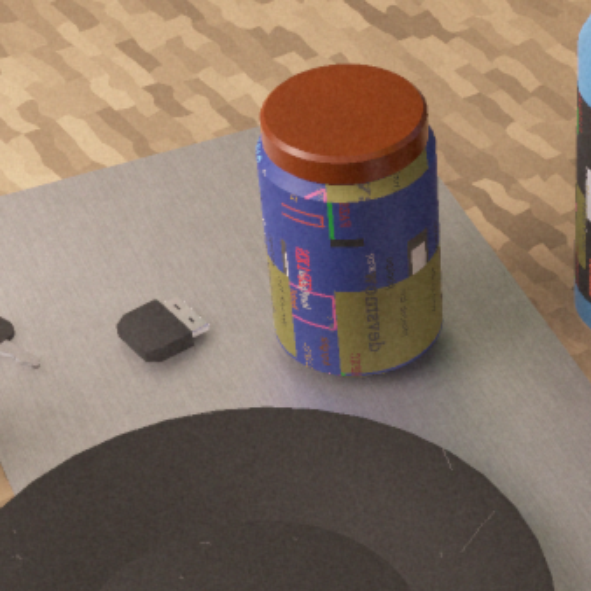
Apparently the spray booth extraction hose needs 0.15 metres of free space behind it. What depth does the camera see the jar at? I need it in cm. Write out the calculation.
Physical span ≈ 13.7 cm
Edges: (337, 66), (370, 375)
Span in the image = √((370 − 337)² + (375 − 66)²) = 311 px
Focal length ≈ 2230 px
Distance from the camera = focal length × physical span ÷ span in the image = 2230 × 13.7 ÷ 311 = 98.2 cm
